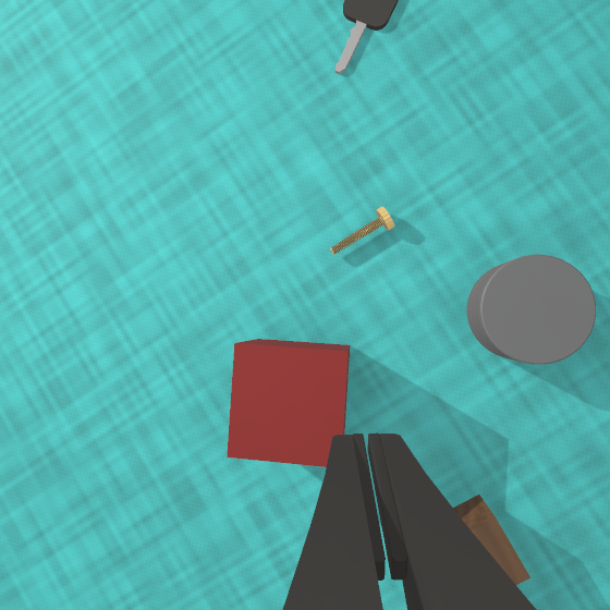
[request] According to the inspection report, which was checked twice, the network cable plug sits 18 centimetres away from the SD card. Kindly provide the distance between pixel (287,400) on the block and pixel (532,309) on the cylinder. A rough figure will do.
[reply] approx. 11 centimetres
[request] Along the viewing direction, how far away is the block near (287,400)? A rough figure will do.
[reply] approx. 19 centimetres
